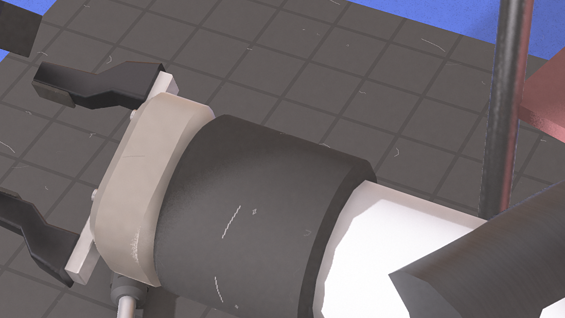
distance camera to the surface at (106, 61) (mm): 1117
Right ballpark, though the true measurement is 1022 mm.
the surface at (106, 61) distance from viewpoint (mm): 1022
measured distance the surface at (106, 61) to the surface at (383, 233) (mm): 478
